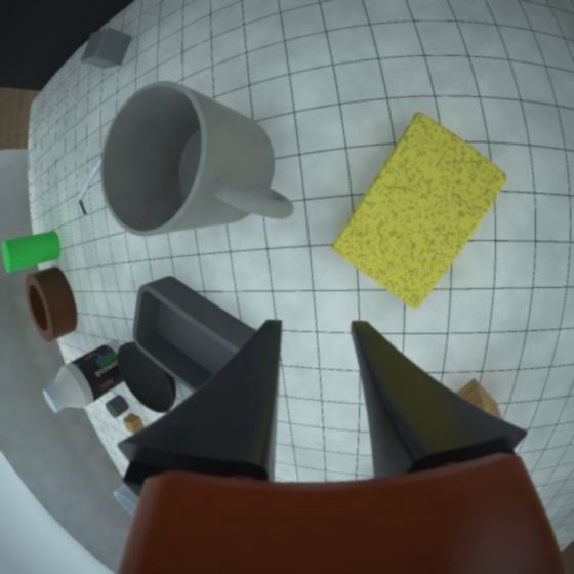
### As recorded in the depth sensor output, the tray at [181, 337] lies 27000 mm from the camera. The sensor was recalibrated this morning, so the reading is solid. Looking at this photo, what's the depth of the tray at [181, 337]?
That 27000 mm doesn't fit this picture. I'd estimate 269 mm.

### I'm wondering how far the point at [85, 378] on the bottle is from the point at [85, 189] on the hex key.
225 mm.

